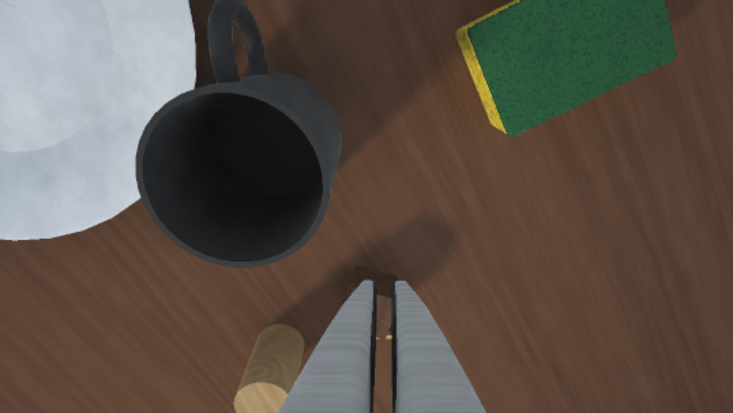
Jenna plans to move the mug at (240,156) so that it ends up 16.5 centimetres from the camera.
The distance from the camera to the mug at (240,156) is 28.8 centimetres.
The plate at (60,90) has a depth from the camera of 27.5 centimetres.
